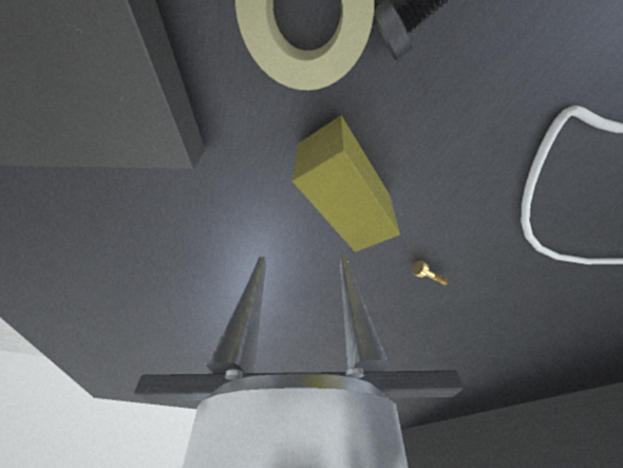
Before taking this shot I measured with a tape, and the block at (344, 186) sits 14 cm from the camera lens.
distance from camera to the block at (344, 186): 14 cm
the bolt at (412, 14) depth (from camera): 11 cm
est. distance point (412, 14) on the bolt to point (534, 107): 9 cm
